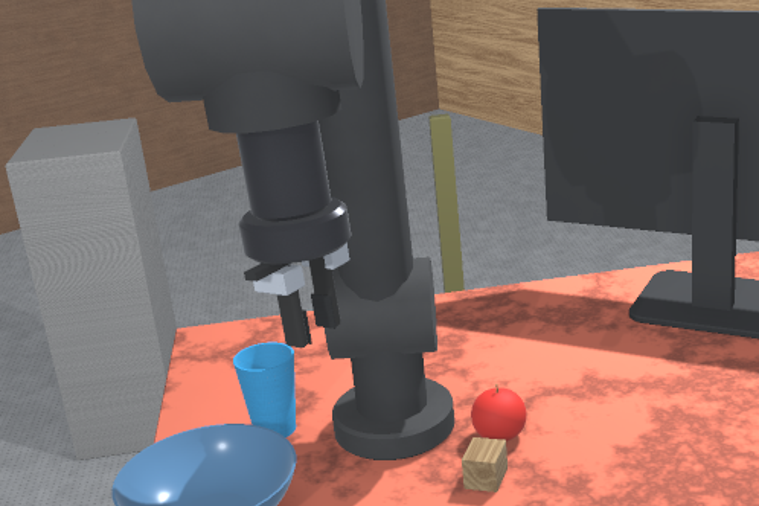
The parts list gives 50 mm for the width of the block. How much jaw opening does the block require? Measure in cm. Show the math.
True size ≈ 5.0 cm (from the question)
There's nothing to calculate: the width is 5.0 cm.
